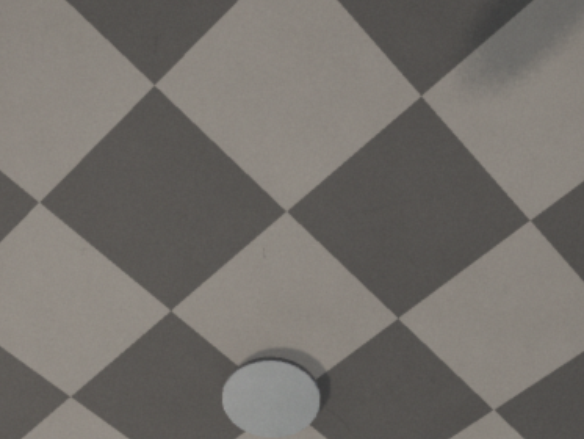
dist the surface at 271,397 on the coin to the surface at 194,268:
4 cm
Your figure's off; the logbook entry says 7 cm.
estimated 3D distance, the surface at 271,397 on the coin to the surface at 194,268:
7 cm
